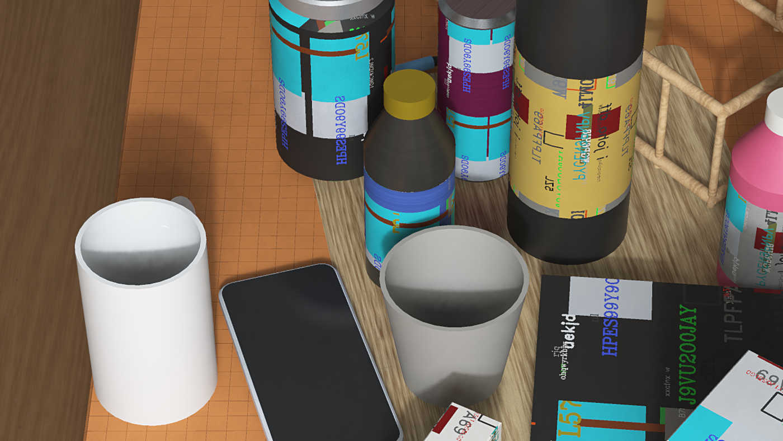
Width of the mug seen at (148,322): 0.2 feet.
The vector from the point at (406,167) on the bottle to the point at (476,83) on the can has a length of 0.3 feet.
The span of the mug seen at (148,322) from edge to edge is 0.2 feet.
